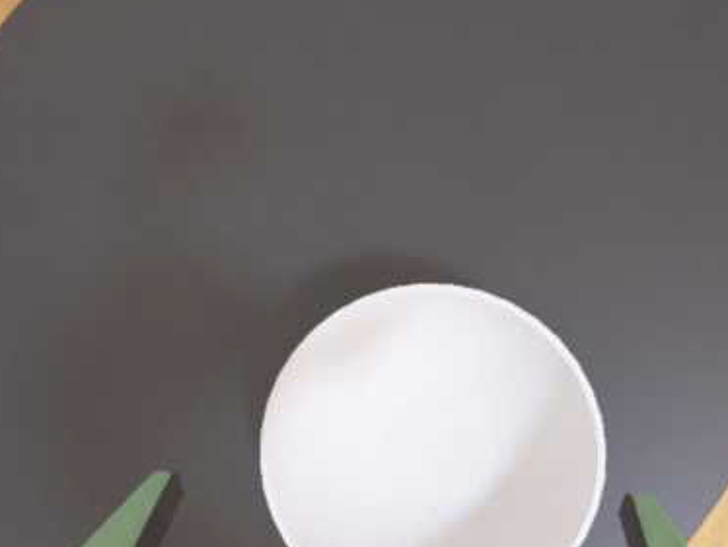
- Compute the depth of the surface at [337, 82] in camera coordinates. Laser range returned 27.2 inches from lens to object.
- Relative to the camera, the surface at [337, 82] sits at a depth of 27.2 inches.
